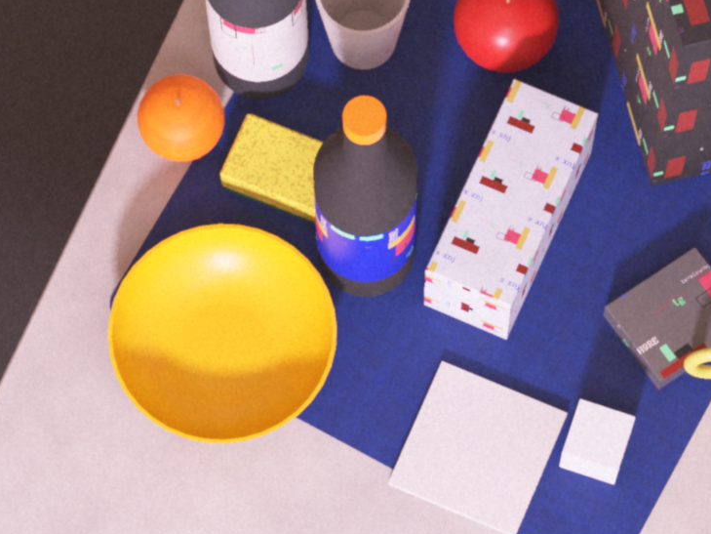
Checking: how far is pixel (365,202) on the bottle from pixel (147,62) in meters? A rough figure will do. Approx. 1.1 m
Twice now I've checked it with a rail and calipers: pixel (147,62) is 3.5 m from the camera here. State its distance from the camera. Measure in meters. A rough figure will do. 3.5 m
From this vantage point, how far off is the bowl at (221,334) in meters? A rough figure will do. Approx. 2.6 m
